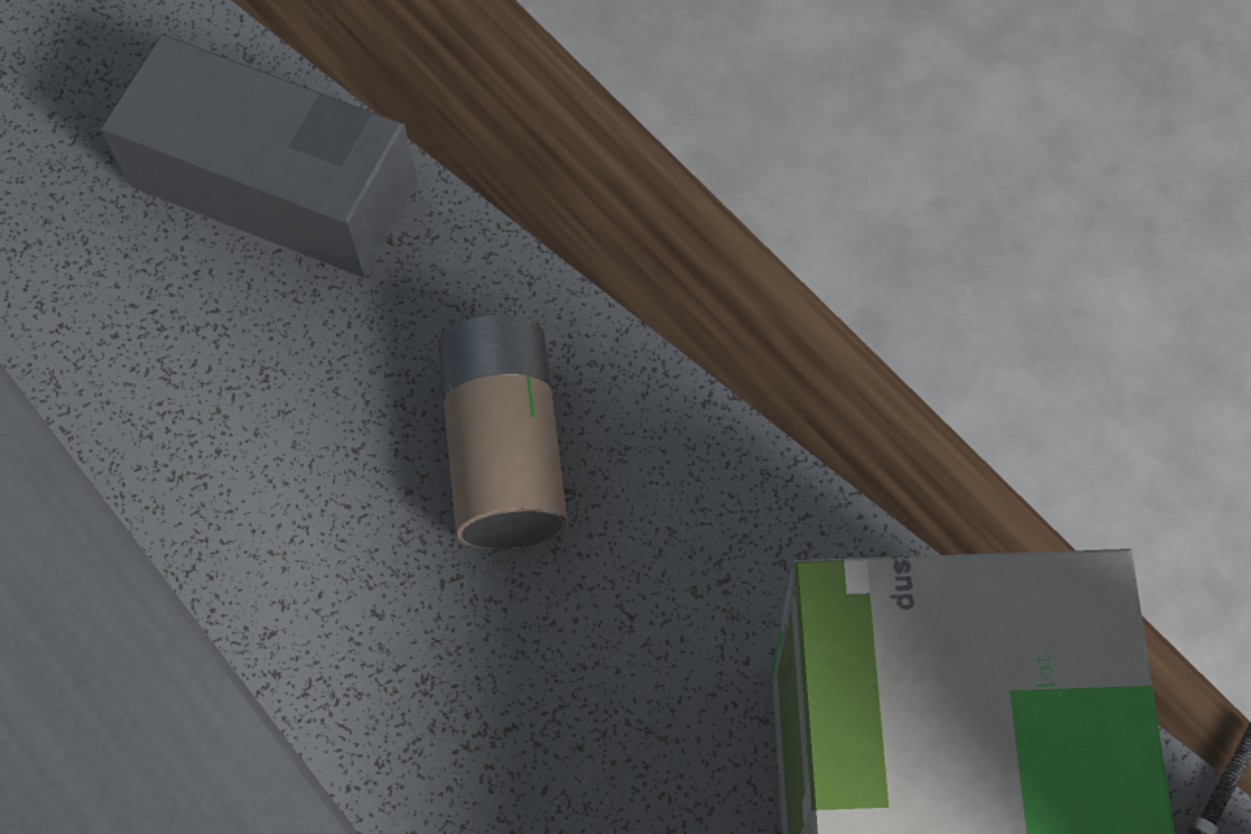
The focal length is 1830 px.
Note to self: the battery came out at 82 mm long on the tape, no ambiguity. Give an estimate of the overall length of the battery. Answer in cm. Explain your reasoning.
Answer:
True span = 8.2 cm (your figure)
There's nothing to calculate: the length is 8.2 cm.
